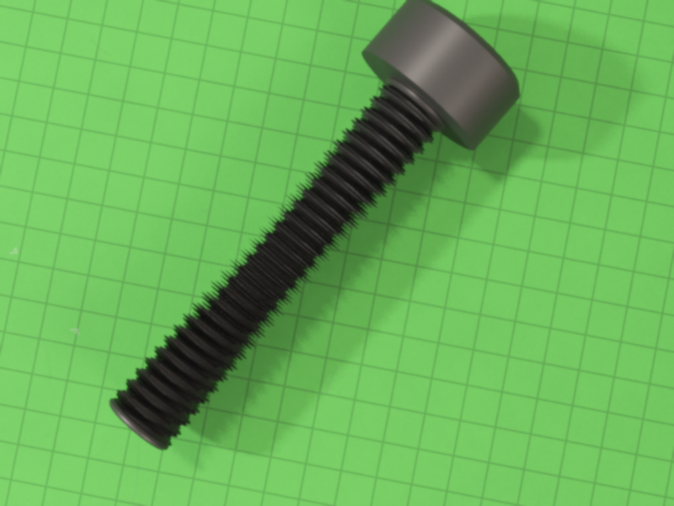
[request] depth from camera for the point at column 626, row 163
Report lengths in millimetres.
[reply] 360 millimeters
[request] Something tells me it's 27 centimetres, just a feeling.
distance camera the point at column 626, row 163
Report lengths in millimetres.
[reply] 360 millimeters
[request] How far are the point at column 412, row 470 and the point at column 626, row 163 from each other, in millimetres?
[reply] 100 millimeters
